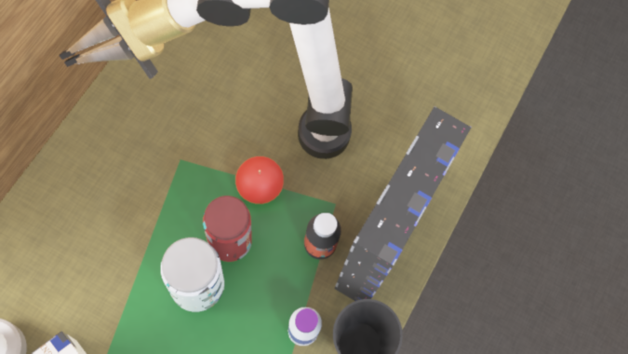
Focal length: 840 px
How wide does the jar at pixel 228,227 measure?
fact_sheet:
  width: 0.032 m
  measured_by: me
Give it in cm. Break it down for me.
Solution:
Real size = 3.2 cm (given)
No estimate is needed, so the answer is 3.2 cm.
